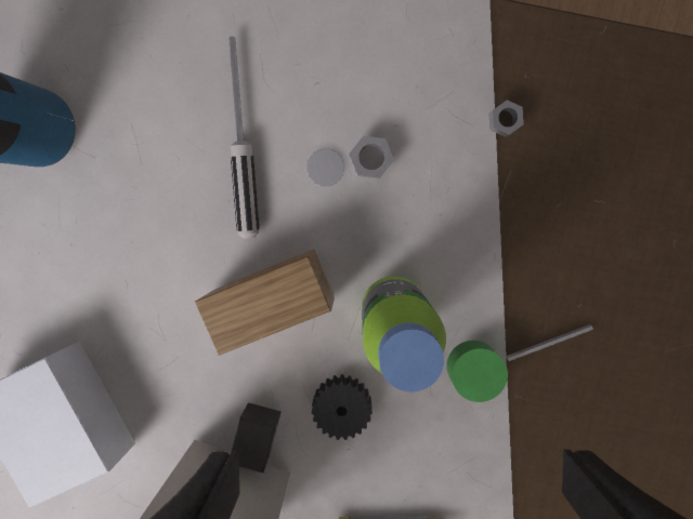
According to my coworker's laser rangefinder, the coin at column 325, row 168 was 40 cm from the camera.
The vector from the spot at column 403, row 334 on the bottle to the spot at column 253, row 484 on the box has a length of 21.6 cm.
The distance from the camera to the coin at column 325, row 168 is 40 cm.
